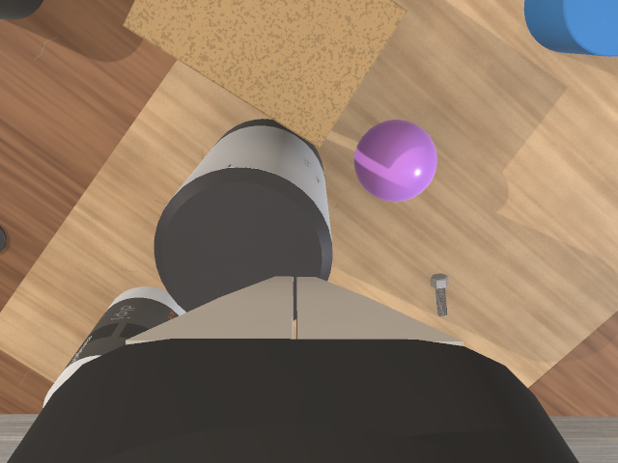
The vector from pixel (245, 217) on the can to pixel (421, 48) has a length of 15.6 cm.
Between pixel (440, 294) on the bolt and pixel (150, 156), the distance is 18.9 cm.
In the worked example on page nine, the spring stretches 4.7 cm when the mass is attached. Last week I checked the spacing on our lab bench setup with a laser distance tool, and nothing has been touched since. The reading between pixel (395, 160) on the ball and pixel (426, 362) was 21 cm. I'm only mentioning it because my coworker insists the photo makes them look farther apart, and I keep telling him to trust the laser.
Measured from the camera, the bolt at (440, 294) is 34.2 cm away.
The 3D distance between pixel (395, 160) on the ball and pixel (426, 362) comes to 21 cm.
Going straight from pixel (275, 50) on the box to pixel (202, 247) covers 9.2 cm.
